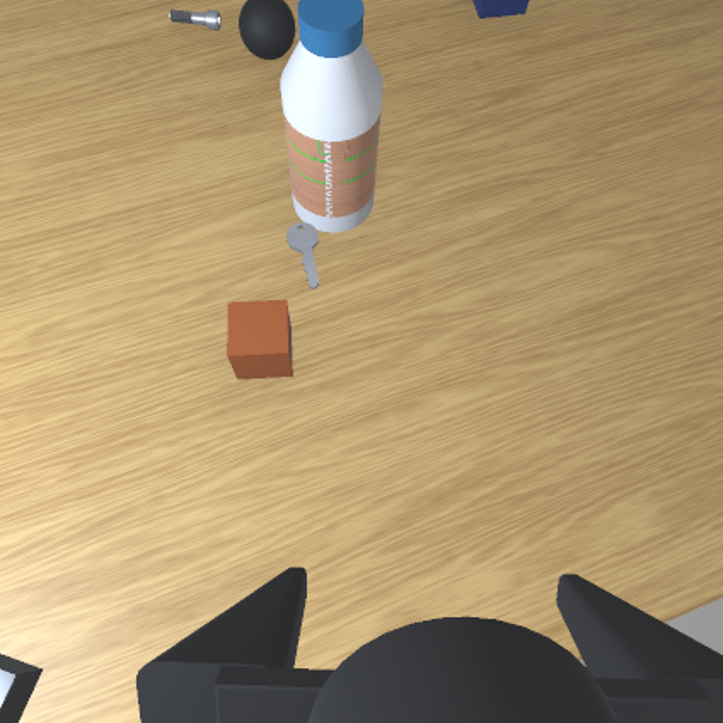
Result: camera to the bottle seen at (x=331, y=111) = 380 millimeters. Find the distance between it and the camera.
380 millimeters
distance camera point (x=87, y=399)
418 millimeters
